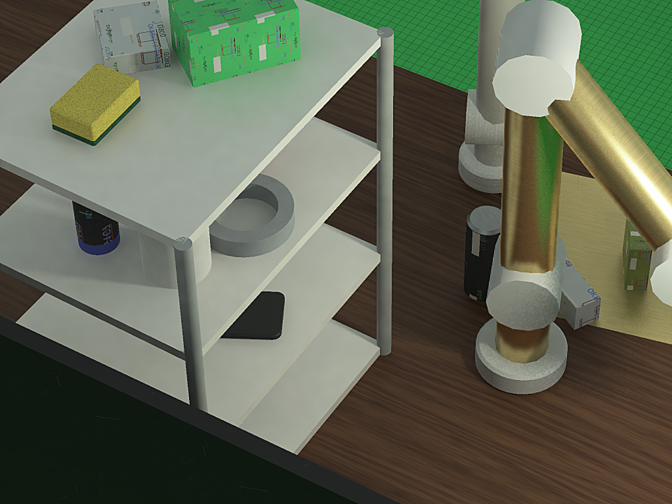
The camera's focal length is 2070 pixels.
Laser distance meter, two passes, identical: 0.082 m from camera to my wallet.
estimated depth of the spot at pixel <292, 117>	2.2 m
